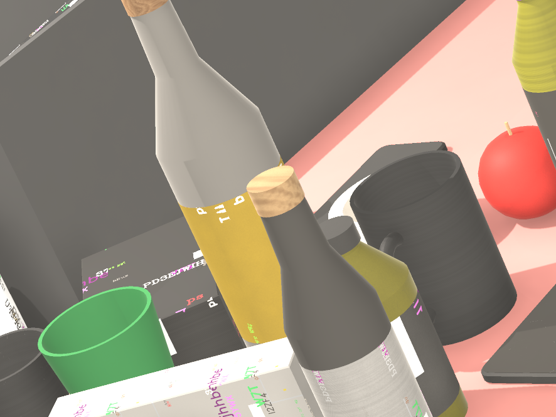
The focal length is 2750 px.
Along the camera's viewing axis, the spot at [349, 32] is 2.3 m out.
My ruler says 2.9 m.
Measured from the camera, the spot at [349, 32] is 2.9 m away.
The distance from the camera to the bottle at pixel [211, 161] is 2.28 m.
